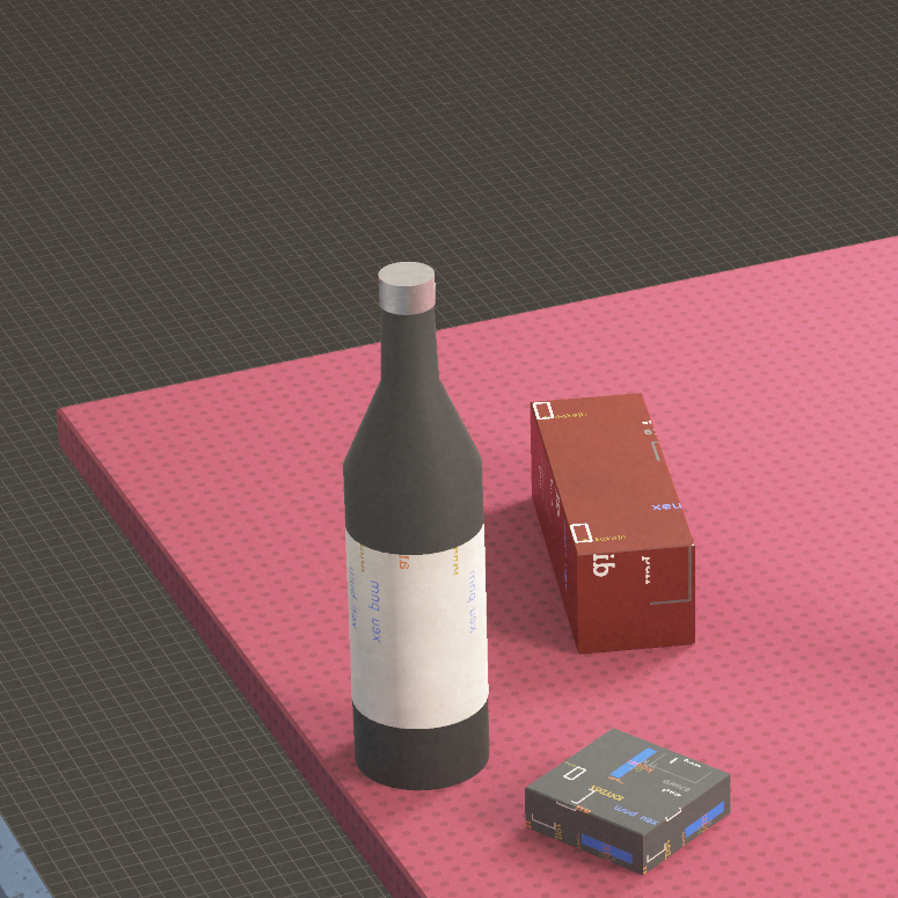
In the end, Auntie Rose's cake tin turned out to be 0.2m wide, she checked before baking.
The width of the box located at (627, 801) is 0.09m.
